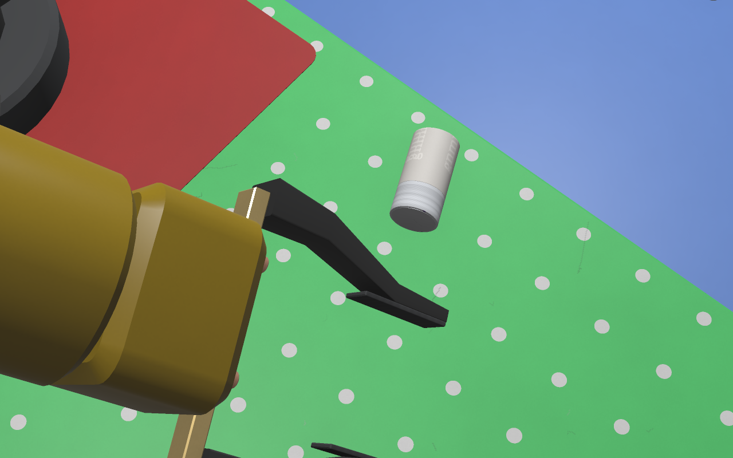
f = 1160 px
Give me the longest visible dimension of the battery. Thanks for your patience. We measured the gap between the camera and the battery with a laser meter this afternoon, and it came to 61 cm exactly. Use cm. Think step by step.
Depth = 61.0 cm, as given
Opposite edges: (410, 229), (439, 128)
Span in pixels = √((439 − 410)² + (229 − 128)²) = 105 px
Actual span = depth × span in pixels / focal length = 61.0 × 105 / 1160 = 5.5 cm
